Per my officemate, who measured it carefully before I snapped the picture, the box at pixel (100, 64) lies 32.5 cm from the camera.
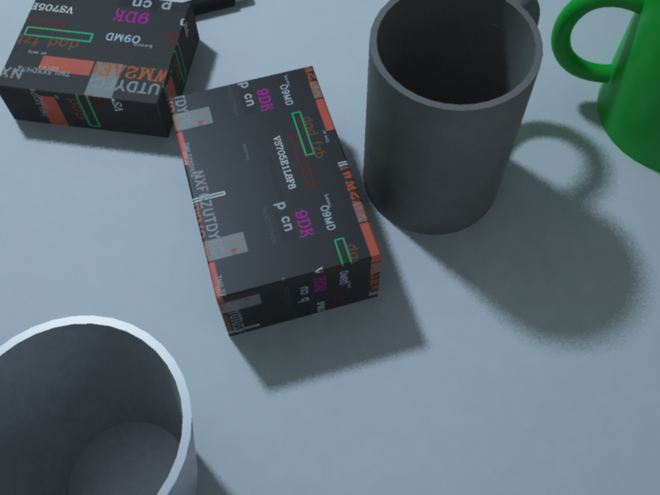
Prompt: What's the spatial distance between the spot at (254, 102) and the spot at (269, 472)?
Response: 14 cm

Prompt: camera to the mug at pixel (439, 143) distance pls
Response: That's 25.6 cm.

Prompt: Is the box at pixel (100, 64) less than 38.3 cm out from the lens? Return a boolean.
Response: True

